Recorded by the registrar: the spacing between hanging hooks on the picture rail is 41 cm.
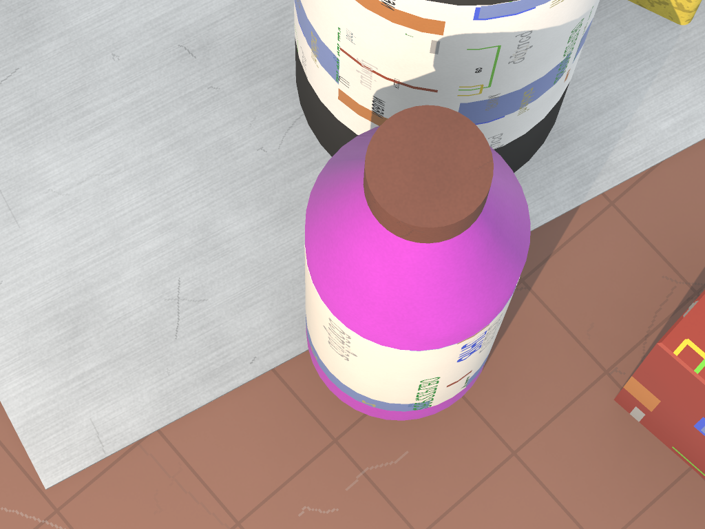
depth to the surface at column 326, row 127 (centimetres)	59.3
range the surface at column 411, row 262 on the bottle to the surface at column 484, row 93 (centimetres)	7.8
